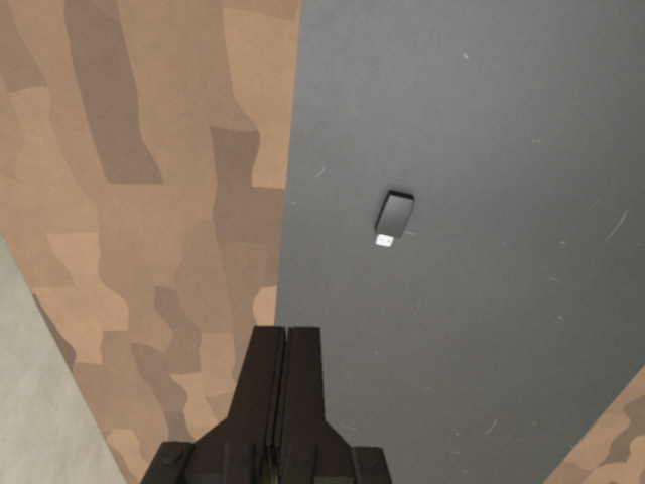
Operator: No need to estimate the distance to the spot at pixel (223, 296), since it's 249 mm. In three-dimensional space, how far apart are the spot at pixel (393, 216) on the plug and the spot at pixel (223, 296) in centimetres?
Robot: about 11.1 cm
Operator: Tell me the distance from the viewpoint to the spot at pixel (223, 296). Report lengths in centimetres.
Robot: 24.9 cm
